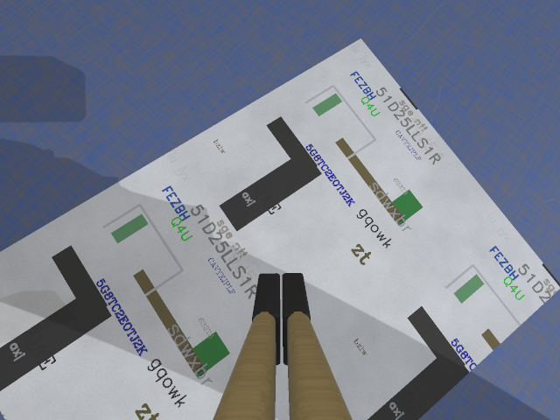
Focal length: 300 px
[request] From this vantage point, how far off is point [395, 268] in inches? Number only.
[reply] 7.2
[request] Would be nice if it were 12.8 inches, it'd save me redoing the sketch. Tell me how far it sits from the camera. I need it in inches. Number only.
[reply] 7.2
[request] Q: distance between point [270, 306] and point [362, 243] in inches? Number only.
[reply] 4.4
